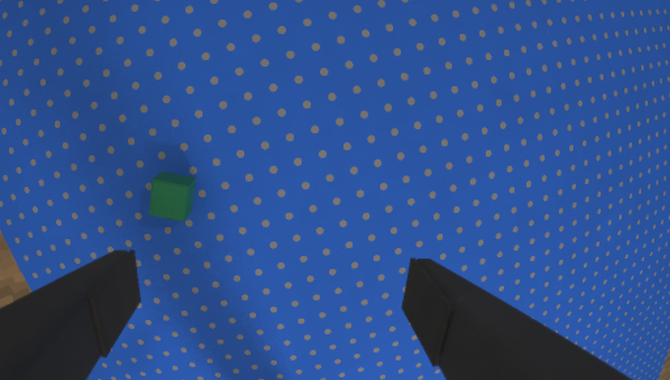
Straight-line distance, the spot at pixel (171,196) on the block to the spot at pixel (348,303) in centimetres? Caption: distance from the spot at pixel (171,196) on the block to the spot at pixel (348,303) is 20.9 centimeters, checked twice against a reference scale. 20.9 centimeters
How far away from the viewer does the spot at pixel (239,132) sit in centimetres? about 32.4 centimeters
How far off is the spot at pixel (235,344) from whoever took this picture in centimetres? about 37.9 centimeters
